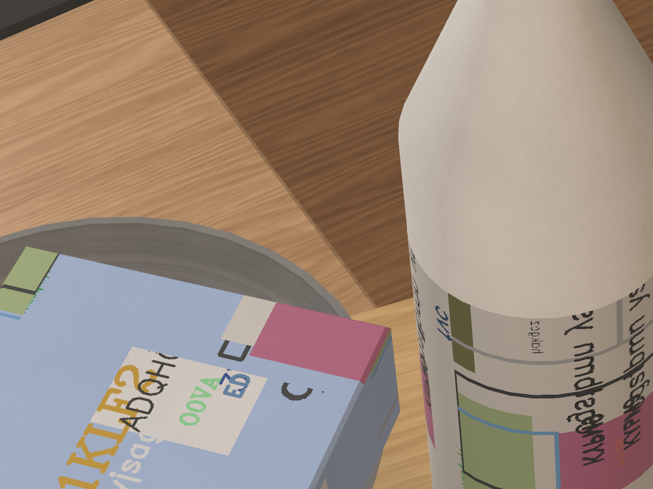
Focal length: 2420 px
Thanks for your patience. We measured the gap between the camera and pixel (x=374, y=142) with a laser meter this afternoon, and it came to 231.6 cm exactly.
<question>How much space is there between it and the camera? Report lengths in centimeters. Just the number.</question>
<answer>231.6</answer>
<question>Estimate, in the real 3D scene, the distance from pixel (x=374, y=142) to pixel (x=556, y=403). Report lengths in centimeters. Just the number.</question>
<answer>159.1</answer>
